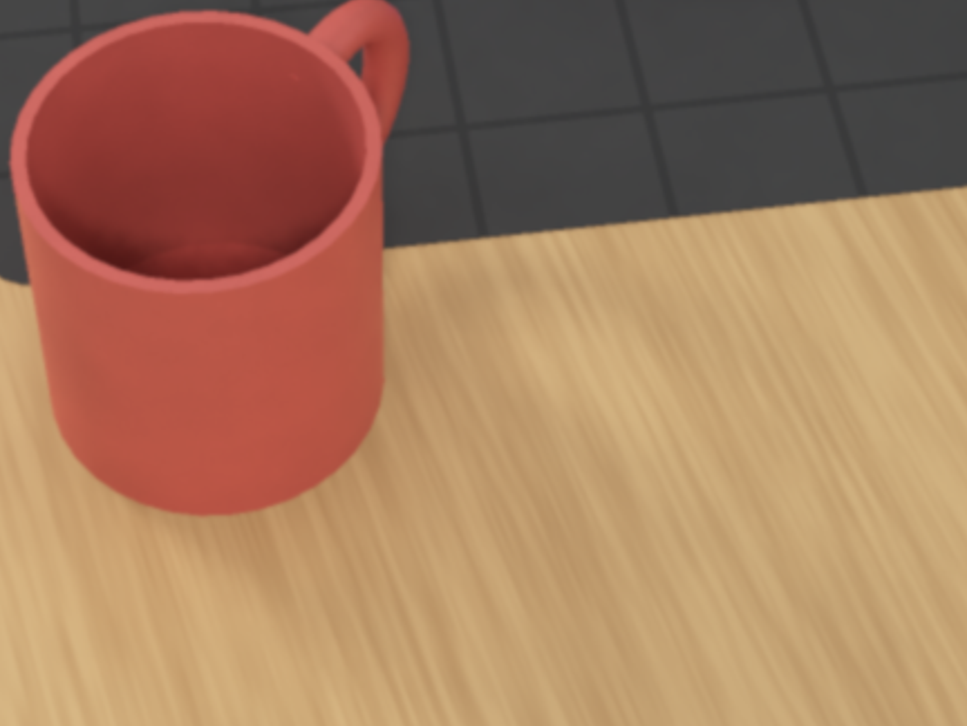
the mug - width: 2.8 inches
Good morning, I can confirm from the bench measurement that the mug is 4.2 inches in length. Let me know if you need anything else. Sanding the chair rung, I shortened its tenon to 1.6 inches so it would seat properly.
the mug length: 4.2 inches
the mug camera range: 24.8 inches
